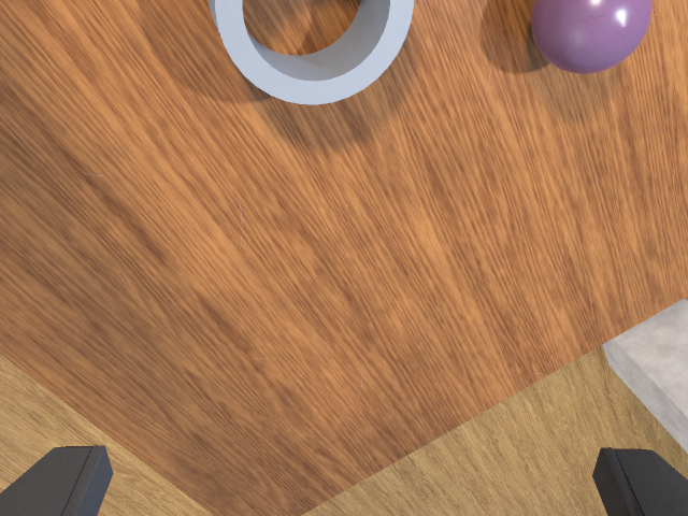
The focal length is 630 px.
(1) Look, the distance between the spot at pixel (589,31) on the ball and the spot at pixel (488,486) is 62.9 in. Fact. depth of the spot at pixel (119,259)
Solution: 13.5 in
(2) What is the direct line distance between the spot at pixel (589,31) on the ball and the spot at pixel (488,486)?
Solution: 62.9 in
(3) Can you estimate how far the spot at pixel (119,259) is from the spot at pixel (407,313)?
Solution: 7.3 in
